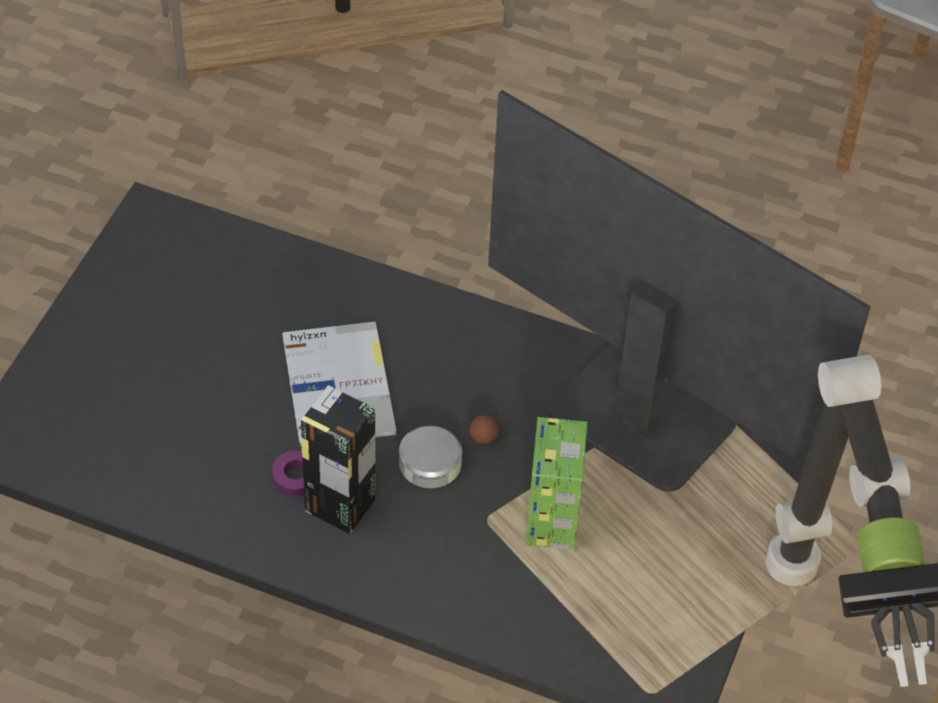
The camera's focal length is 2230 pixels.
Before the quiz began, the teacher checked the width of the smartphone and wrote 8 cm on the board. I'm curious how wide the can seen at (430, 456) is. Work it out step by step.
Distance from the camera ~ 299.4 cm
Edge pixels: (399, 457), (461, 457)
Size in pixels = 461 - 399 = 62 px
Actual size = distance from the camera * size in pixels / focal length = 299.4 * 62 / 2230 = 8.3 cm
